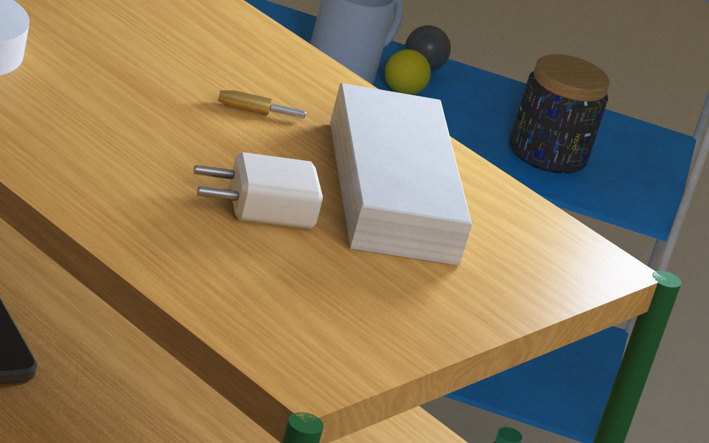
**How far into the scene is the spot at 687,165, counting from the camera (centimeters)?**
Estimated at 252 cm.

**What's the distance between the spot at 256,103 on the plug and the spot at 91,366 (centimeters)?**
Around 17 cm.

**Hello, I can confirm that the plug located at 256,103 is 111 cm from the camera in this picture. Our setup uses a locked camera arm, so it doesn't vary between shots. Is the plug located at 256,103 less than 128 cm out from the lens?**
Yes.

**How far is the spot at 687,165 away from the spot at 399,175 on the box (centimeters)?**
It comes to 152 cm.

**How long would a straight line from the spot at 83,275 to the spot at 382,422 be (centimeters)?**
Straight line: 26 cm.

